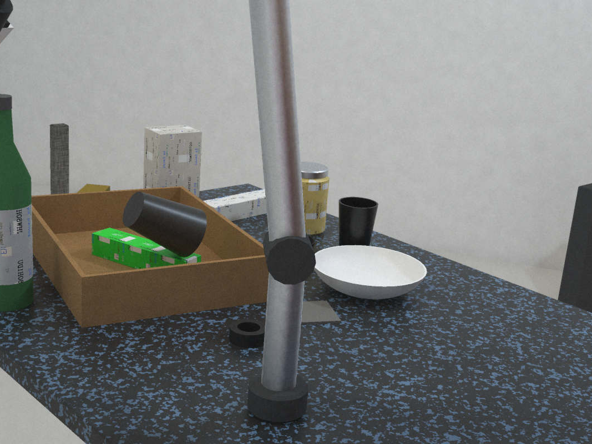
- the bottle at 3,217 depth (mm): 1163
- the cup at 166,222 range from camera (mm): 1285
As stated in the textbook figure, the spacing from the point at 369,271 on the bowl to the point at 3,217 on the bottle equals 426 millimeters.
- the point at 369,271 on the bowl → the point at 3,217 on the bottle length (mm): 426
